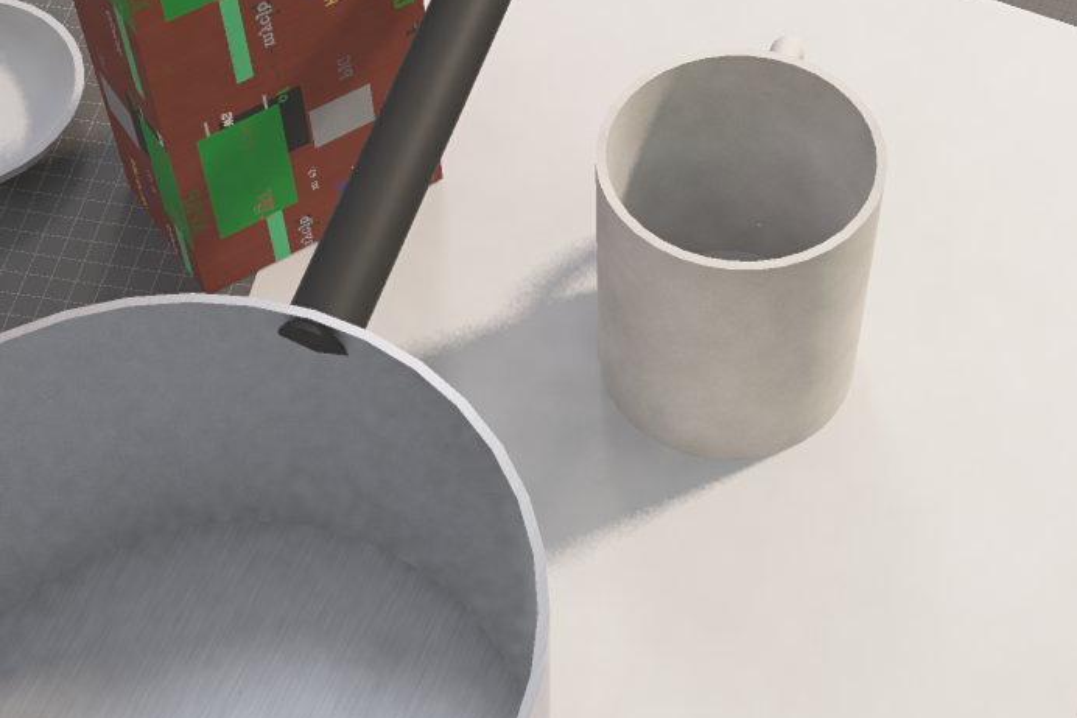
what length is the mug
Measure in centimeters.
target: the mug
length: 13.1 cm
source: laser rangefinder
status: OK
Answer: 13.1 centimetres
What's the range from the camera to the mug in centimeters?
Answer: 69.3 centimetres
